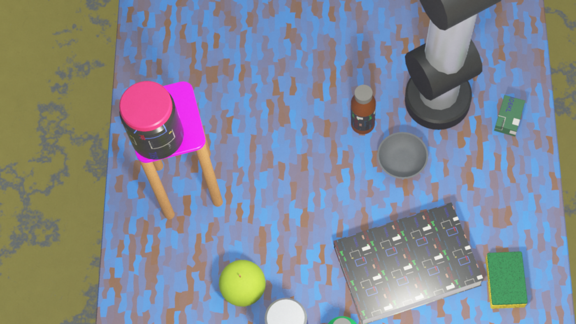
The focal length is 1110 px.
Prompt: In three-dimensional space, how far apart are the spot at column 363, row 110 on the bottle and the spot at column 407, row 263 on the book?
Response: About 0.27 meters, straight-line.

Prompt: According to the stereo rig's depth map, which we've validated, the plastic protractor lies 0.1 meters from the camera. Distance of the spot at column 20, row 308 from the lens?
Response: I'd say 2.65 meters.

